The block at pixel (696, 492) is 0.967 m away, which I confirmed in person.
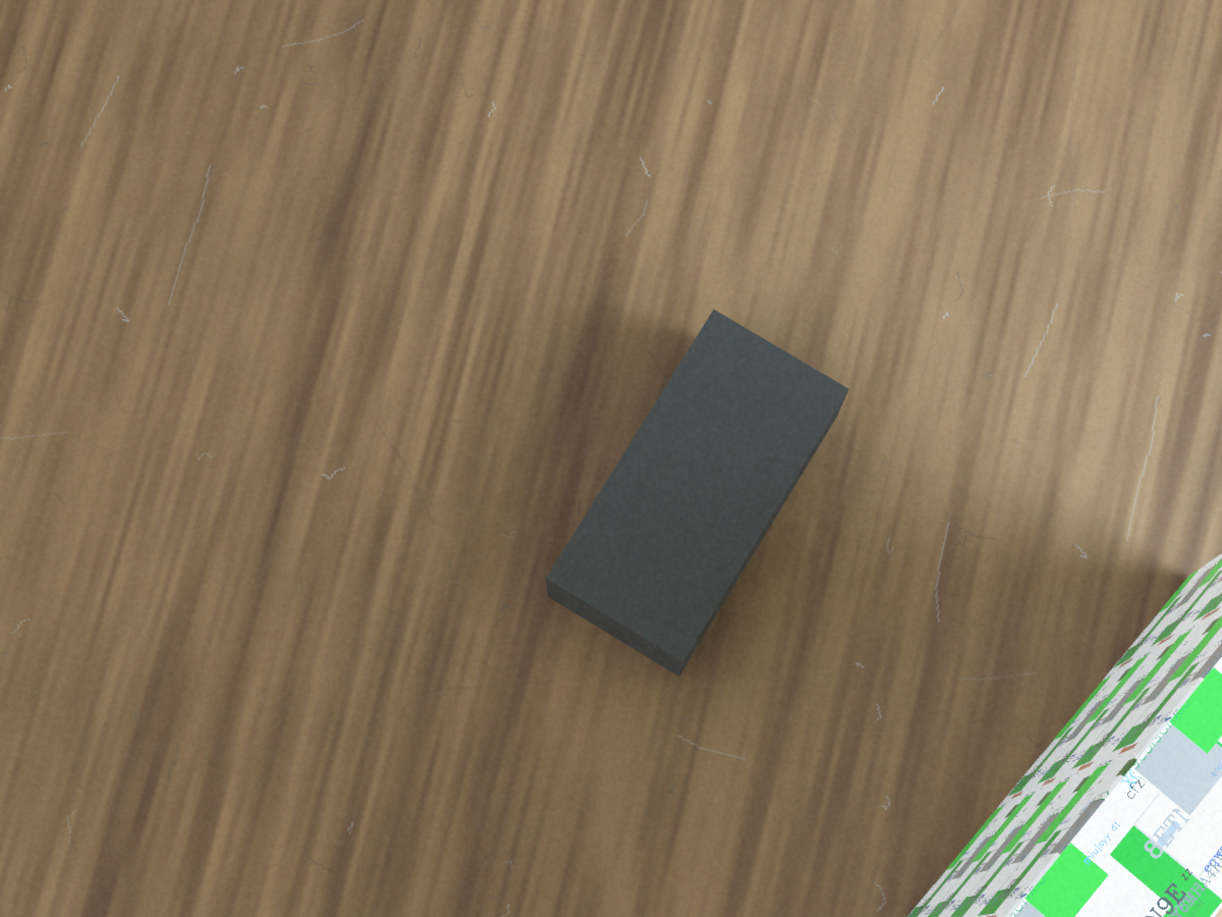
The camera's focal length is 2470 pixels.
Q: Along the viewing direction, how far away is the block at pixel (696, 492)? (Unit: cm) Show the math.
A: Depth = 96.7 cm (your figure)
Answer: 96.7 cm
